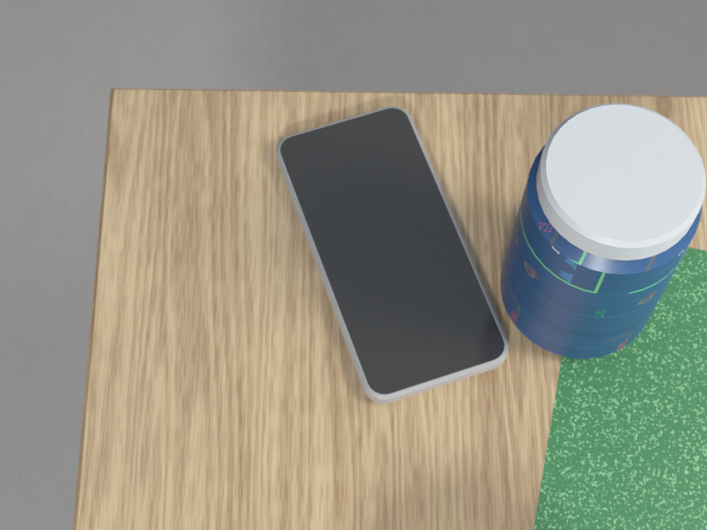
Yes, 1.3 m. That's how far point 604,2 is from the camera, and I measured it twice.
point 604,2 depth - 1.3 m
